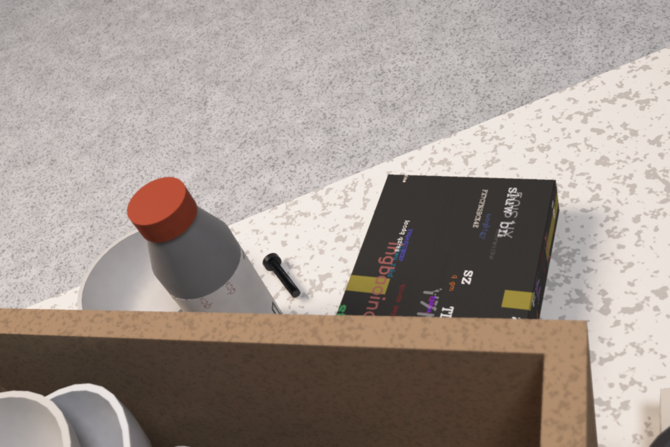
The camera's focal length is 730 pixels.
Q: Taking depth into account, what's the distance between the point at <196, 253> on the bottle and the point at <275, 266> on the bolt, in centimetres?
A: around 11cm
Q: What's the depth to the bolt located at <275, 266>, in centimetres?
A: around 45cm
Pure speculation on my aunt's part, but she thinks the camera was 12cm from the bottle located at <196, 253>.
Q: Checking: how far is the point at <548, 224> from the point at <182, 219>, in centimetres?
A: around 19cm
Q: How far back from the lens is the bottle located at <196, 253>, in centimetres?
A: around 35cm
